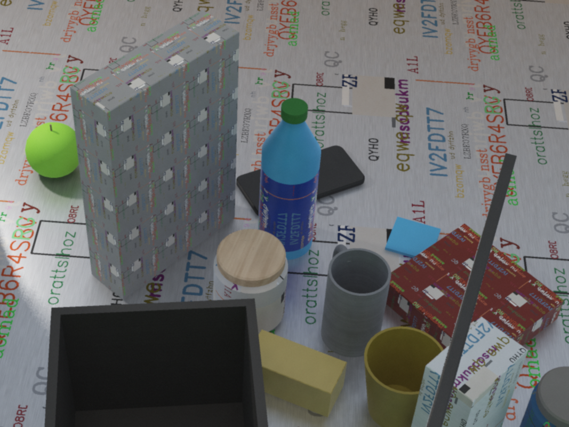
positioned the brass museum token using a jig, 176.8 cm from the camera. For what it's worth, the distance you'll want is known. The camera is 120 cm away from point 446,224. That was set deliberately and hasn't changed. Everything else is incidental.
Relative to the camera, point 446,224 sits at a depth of 120 cm.
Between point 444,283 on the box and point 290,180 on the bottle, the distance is 18.6 cm.
